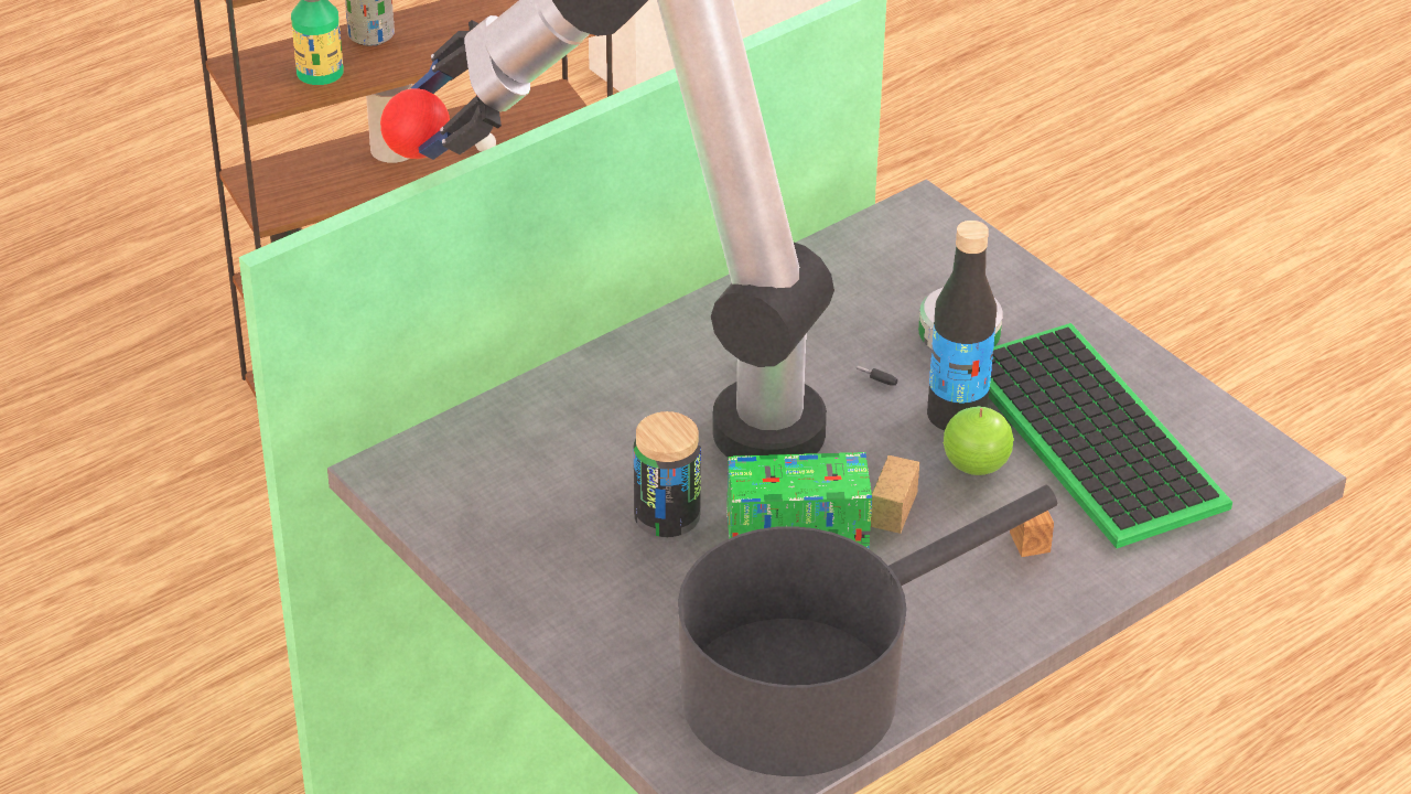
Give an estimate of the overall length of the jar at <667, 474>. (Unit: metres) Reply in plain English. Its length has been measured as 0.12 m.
It's 0.12 m long.
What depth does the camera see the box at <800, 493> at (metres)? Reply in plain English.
2.66 m.
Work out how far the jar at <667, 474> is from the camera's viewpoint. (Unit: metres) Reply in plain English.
2.66 m from the camera.
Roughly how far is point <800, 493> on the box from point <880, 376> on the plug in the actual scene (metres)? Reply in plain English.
It comes to 0.27 m.
